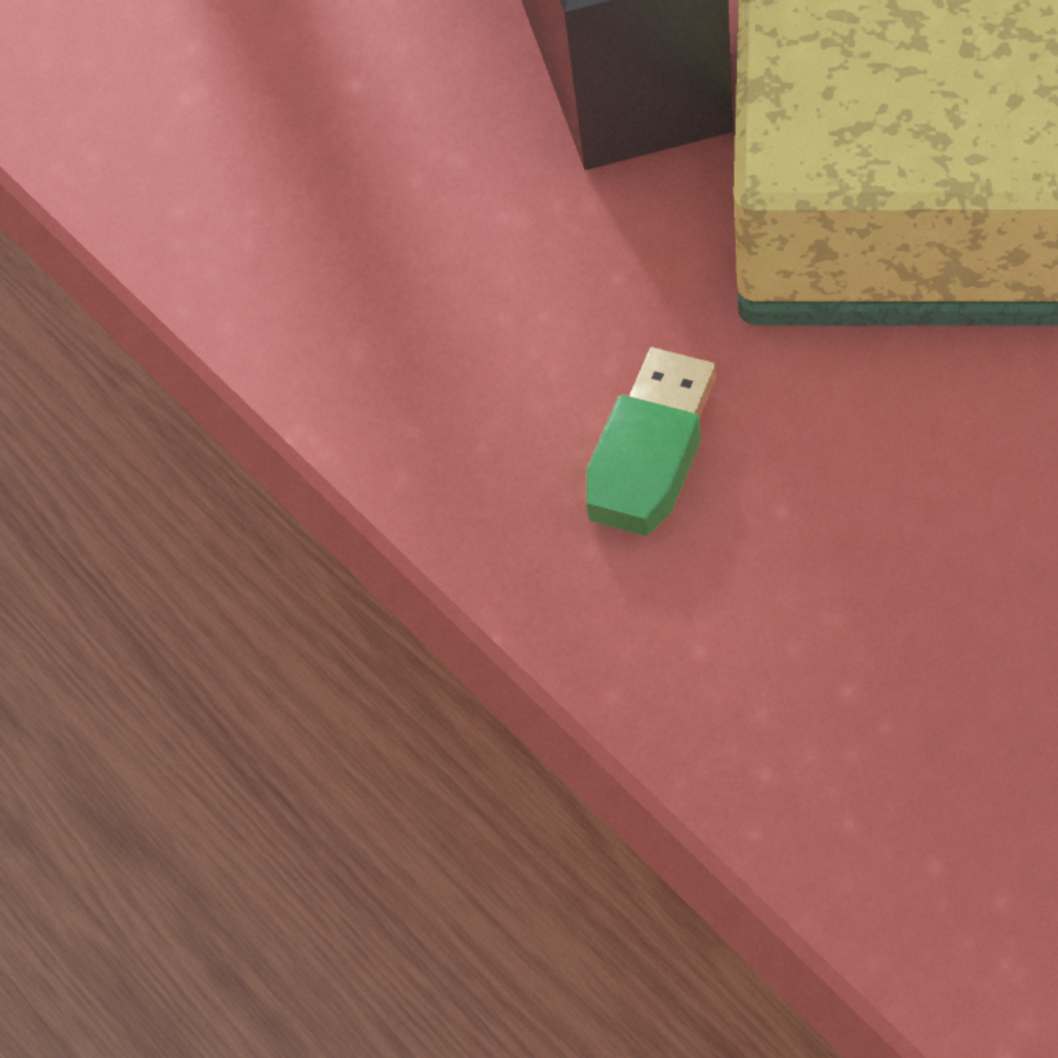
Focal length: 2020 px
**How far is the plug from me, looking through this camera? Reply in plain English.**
Looks like 339 mm.

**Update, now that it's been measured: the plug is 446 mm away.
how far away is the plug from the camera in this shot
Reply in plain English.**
It's 446 mm away.

